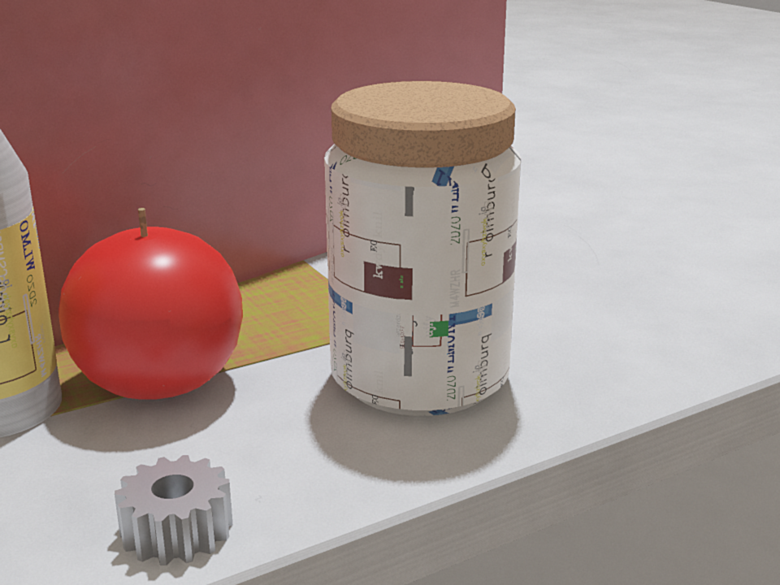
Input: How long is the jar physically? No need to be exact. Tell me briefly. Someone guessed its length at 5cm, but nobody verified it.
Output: close to 12cm
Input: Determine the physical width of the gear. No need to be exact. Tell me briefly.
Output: Probably around 3cm.
